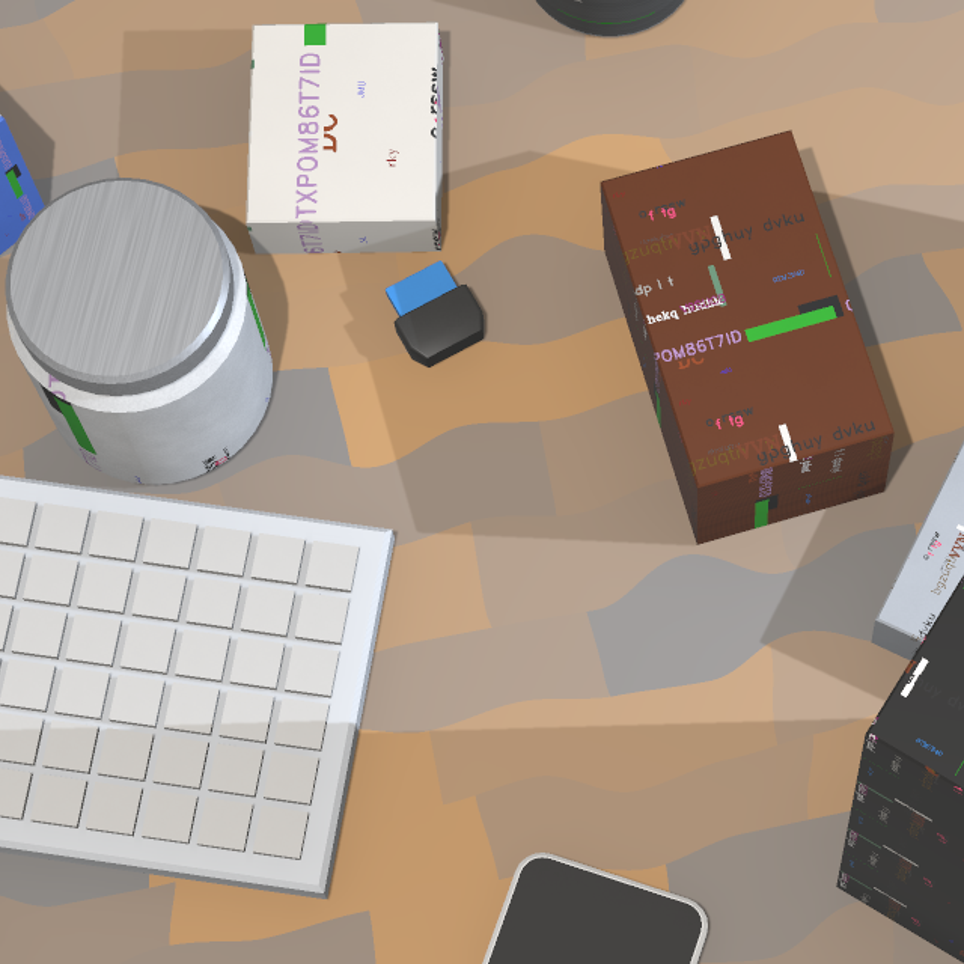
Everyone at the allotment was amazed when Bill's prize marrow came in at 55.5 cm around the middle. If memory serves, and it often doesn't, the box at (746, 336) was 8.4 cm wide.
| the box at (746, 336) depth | 109.5 cm |
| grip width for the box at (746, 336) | 7.6 cm |
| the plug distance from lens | 115.1 cm |
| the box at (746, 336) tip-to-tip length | 13 cm |
